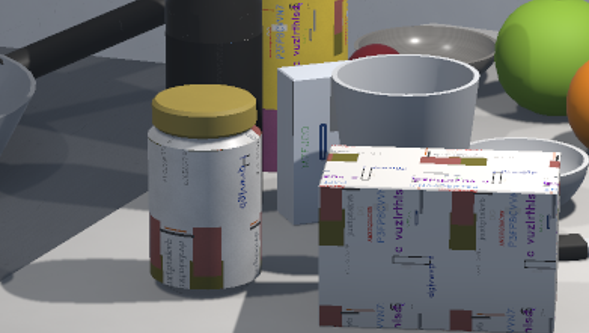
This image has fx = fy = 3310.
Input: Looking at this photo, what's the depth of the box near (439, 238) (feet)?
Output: 5.7
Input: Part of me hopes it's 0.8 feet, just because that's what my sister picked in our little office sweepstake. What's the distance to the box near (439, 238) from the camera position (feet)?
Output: 5.7
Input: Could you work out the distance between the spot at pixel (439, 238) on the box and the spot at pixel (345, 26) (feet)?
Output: 1
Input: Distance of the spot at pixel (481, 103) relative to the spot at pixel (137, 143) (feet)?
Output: 0.8
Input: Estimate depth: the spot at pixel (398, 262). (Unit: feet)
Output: 5.7
